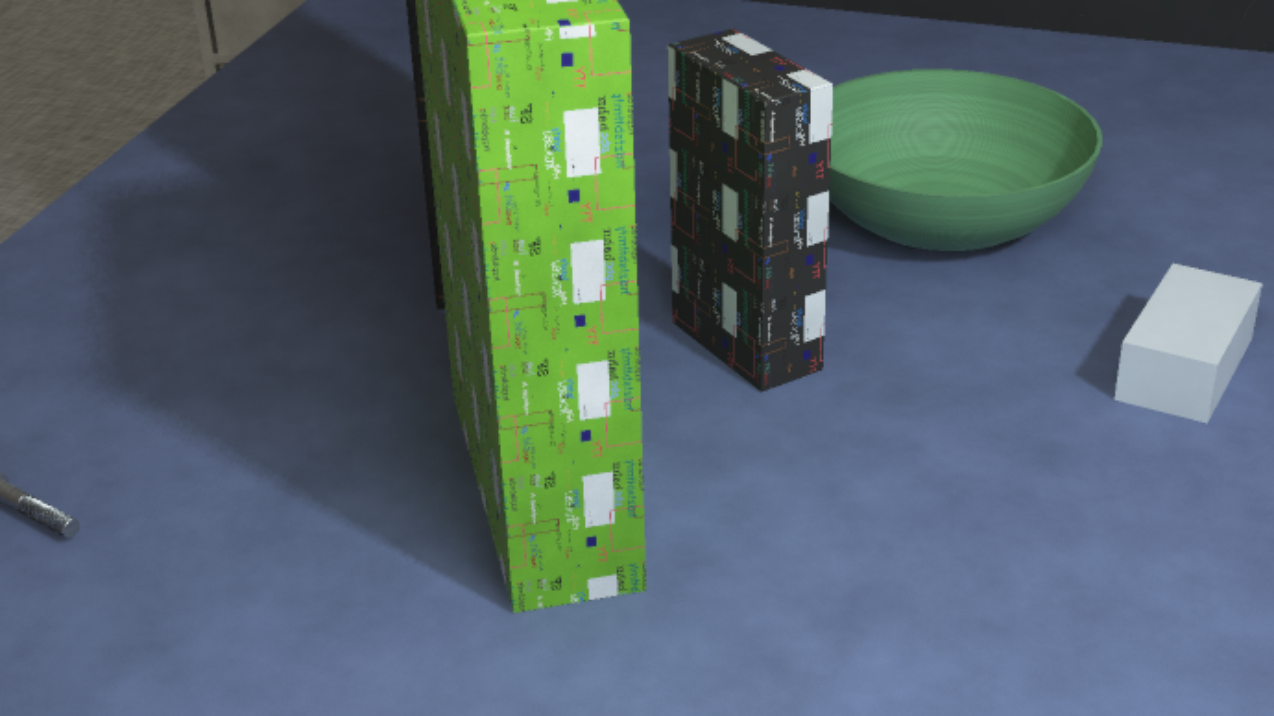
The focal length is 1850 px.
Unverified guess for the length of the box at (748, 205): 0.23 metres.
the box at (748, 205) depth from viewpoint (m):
0.96
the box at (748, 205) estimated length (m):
0.18
